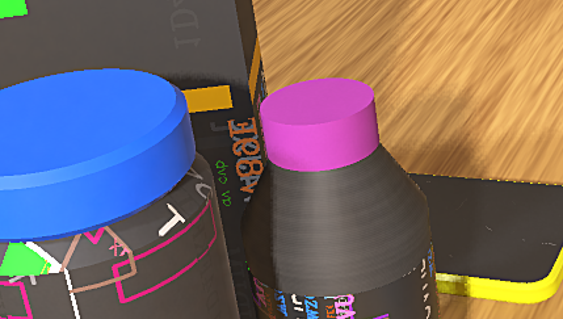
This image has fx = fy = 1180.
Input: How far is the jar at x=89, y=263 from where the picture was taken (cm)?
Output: Somewhere near 23.4cm.
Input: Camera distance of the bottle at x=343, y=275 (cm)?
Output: The bottle at x=343, y=275 sits about 30.3cm away.
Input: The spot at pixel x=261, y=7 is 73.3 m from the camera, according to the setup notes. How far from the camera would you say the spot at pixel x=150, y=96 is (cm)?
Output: Depth: 25.6cm.
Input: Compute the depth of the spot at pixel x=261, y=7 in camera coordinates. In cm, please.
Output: I think there's been a mix-up: it looks like 73.3cm, not 73.3 m.
